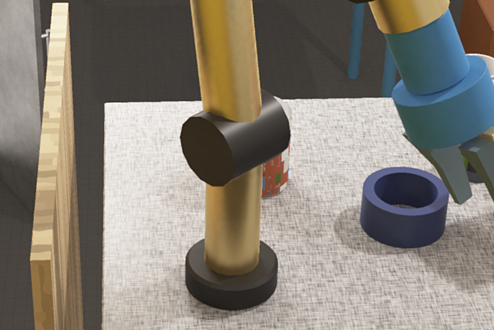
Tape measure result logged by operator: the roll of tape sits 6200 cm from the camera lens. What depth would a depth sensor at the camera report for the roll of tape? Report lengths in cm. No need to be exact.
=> About 154 cm, going by the photo. Is 6200 cm a typo?
